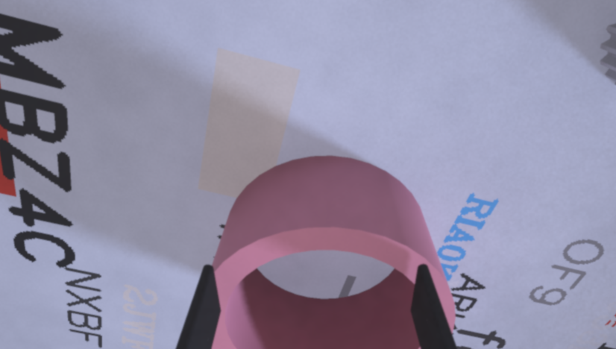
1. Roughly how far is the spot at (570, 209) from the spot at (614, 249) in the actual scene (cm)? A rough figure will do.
4
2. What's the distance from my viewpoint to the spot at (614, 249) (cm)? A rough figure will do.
19
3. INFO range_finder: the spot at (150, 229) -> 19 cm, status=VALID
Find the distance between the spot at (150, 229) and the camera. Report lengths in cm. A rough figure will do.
19
